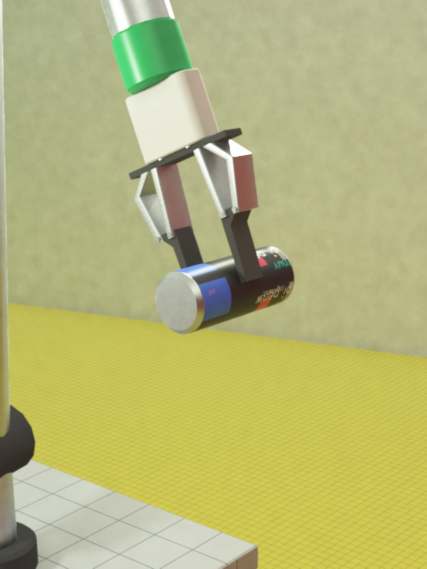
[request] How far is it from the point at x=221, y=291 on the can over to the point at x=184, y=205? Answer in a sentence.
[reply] Measured point to point, the point at x=221, y=291 on the can and the point at x=184, y=205 are 11 cm apart.
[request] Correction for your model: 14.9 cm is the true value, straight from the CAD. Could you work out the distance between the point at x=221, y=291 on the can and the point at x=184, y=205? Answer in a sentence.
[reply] Measured in 3D, the distance from the point at x=221, y=291 on the can to the point at x=184, y=205 is 14.9 cm.
